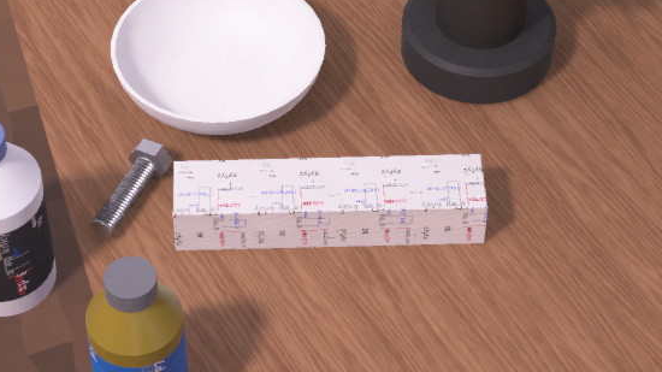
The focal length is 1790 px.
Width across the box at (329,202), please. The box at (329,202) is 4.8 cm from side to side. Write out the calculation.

Real size ~ 4.8 cm (as stated)
So the width is 4.8 cm.
